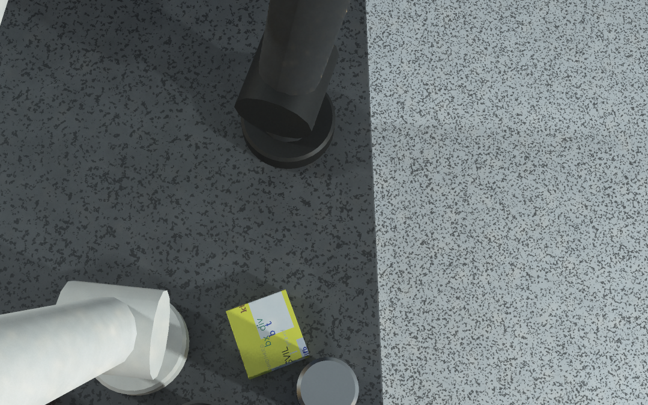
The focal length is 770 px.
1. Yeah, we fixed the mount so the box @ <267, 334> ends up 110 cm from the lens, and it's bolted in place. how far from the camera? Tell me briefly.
You said it's 110 cm.
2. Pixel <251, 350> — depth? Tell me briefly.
It's 109 cm away.
